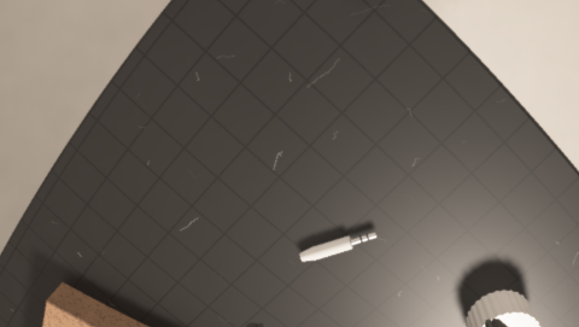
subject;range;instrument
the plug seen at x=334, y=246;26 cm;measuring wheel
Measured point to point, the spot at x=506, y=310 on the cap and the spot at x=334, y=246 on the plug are 9.9 cm apart.
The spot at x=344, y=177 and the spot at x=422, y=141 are 4.3 cm apart.
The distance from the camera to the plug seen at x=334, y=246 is 26 cm.
